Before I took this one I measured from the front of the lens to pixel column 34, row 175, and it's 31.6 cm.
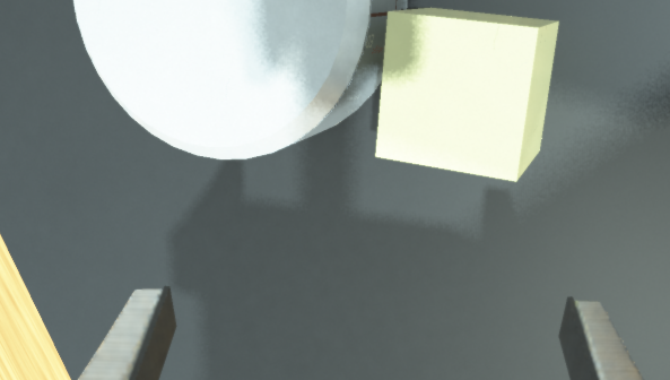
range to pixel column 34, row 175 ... 31.6 cm
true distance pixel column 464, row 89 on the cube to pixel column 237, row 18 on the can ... 6.9 cm
